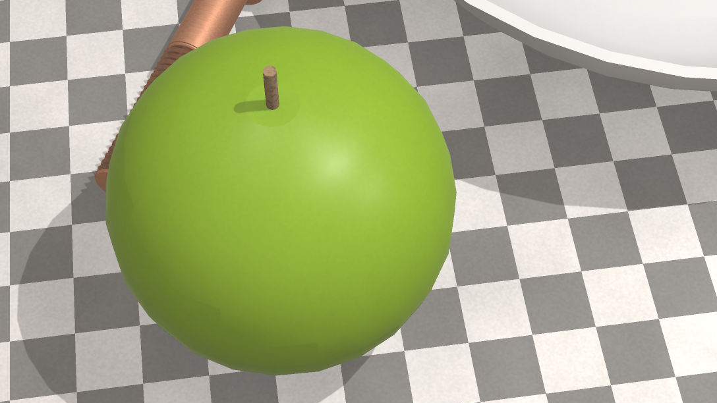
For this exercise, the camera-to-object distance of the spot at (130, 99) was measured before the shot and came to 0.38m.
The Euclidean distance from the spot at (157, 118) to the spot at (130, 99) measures 0.09m.
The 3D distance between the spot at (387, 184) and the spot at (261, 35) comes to 0.05m.
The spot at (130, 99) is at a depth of 0.38m.
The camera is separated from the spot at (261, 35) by 0.3m.
